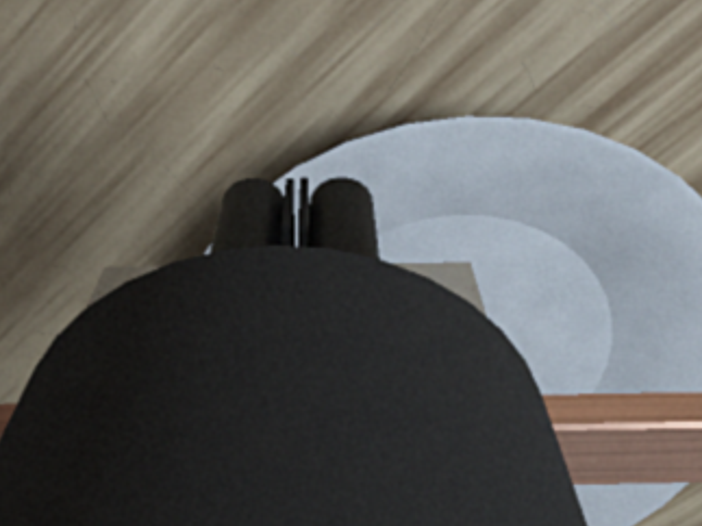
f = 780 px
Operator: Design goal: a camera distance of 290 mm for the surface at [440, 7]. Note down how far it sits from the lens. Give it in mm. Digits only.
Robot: 225
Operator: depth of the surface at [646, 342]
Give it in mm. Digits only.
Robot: 286
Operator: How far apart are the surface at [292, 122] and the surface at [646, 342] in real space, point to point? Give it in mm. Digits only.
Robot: 150
